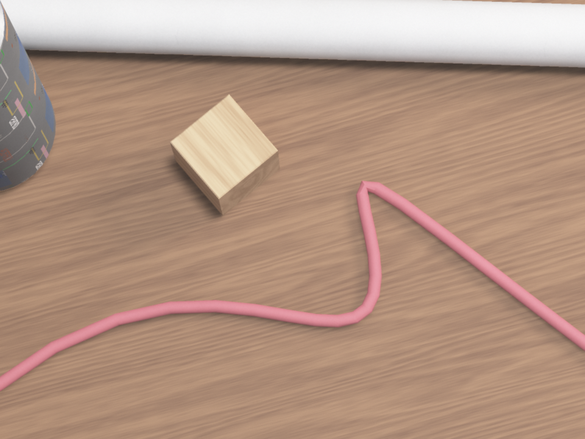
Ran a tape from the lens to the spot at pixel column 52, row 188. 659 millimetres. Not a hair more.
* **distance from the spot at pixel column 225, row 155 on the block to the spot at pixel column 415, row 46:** 73 millimetres
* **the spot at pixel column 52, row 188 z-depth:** 659 millimetres
